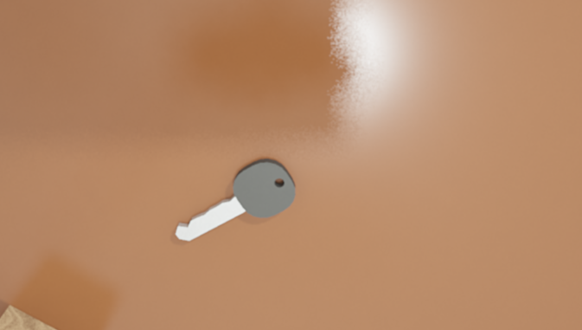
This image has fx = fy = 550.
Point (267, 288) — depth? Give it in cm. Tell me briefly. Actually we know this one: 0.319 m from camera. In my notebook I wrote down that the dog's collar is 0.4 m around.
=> I'll go with the given 31.9cm.
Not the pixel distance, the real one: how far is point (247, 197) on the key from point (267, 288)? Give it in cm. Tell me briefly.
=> Straight line: 6.3cm.
